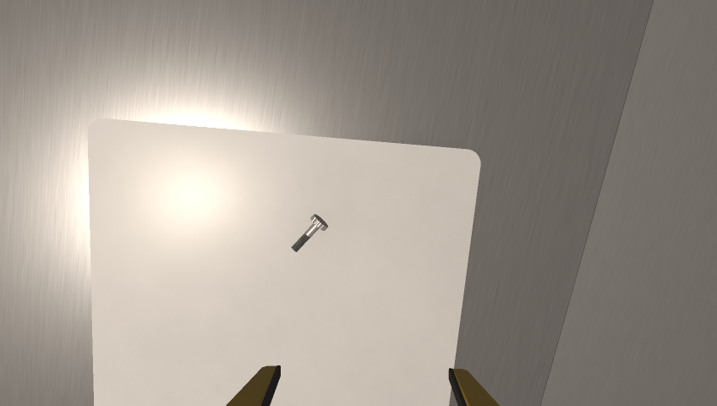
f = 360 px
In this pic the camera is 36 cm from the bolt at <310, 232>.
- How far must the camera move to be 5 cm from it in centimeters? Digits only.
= 31
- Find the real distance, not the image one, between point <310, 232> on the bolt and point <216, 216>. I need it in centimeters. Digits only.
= 10
